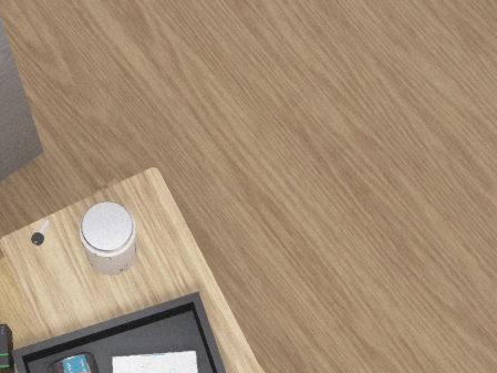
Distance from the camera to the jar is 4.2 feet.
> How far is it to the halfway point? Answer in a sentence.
That comes to 2.1 feet.
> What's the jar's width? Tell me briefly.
0.2 feet wide.
